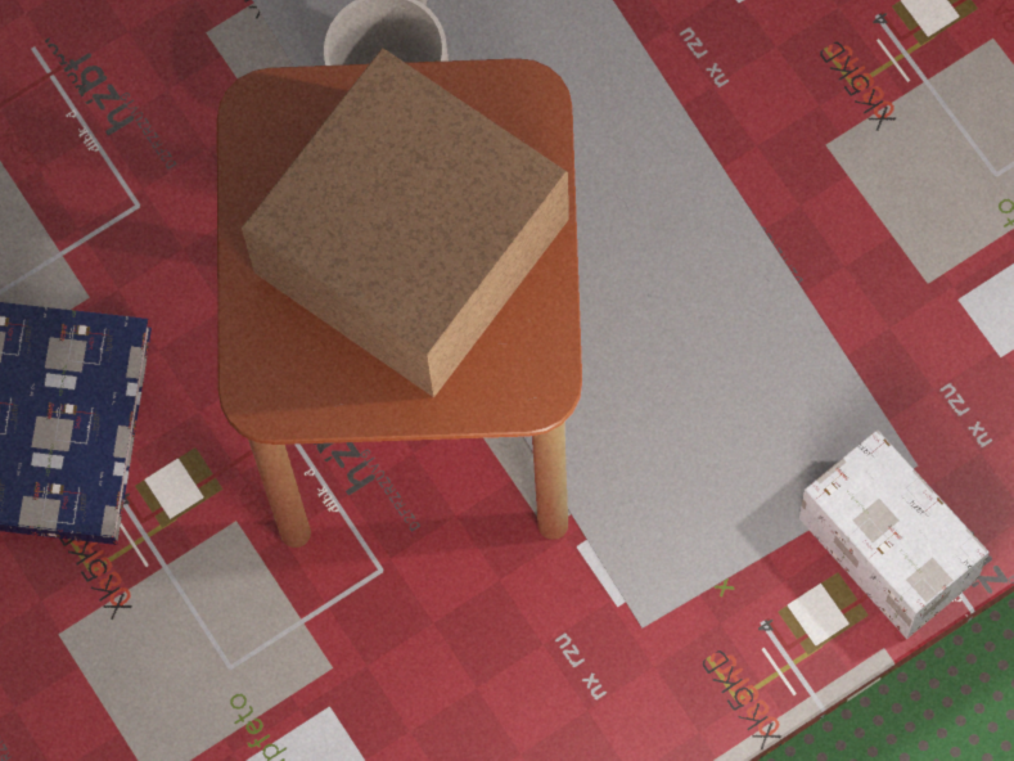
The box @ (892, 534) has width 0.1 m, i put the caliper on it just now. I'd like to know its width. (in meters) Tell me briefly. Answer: 0.1 m wide.
